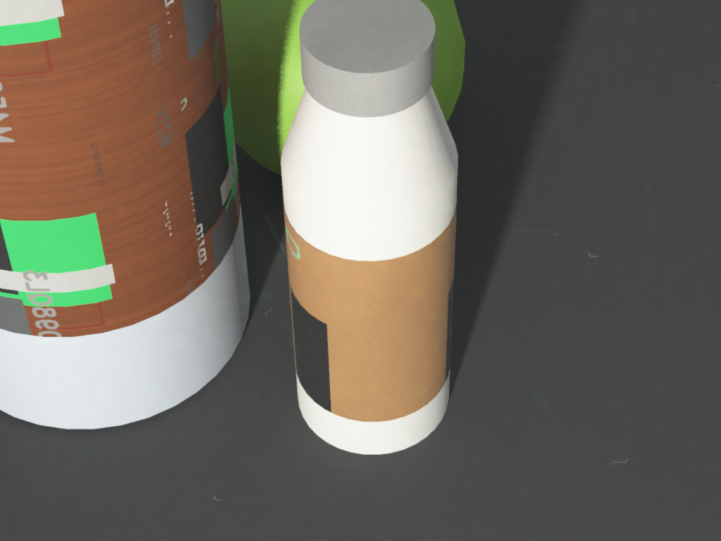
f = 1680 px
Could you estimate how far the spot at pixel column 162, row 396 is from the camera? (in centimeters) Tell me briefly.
I'd estimate 46.1 centimeters.
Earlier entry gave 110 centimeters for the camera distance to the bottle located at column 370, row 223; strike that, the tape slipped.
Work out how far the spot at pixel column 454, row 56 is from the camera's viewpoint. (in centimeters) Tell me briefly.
49.2 centimeters.
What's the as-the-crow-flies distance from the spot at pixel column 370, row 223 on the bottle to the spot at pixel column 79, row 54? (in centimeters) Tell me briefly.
roughly 7.6 centimeters
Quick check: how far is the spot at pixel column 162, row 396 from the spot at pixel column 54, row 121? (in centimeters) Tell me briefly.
Around 10.9 centimeters, point to point.
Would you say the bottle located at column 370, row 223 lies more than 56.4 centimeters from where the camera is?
no
